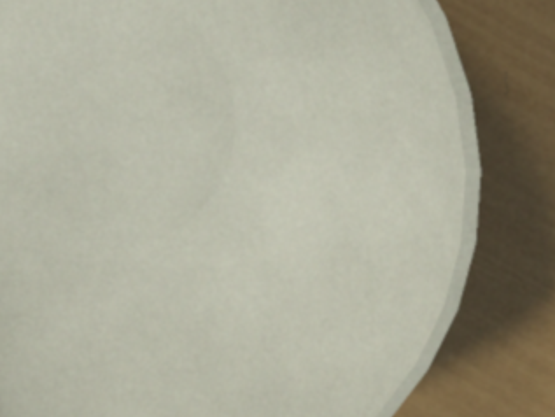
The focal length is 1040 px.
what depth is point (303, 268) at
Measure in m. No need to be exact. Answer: about 0.26 m
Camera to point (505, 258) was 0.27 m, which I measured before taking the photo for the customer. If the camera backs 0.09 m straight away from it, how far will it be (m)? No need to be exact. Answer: 0.36 m
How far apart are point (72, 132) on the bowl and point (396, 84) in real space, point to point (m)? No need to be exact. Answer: about 0.09 m
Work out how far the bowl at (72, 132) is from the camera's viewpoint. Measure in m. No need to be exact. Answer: about 0.26 m
